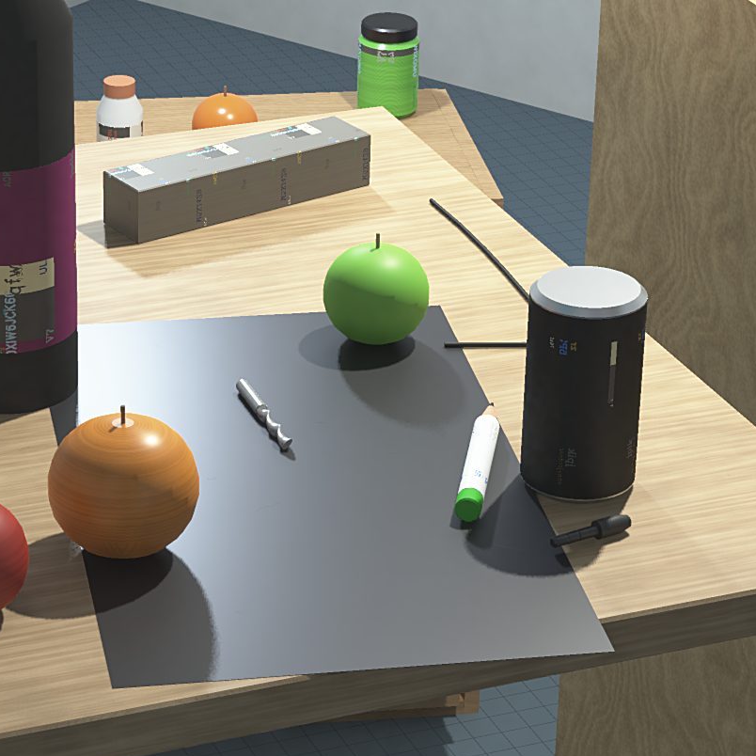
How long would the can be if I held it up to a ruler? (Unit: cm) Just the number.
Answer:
13
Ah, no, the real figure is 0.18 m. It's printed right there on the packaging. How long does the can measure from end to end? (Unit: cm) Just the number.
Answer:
18
